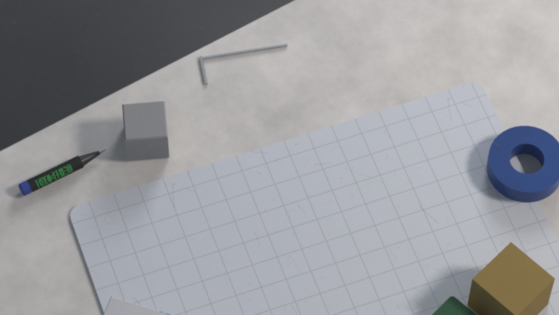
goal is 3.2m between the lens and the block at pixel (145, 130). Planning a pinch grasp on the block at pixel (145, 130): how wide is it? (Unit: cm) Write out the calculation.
Distance ≈ 189.8 cm
Edges: (124, 132), (166, 129)
Apparent span = √((166 - 124)² + (132 - 129)²) = 42 px
Focal length ≈ 2100 px
Physical span = distance × apparent span / focal length = 189.8 × 42 / 2100 = 3.8 cm
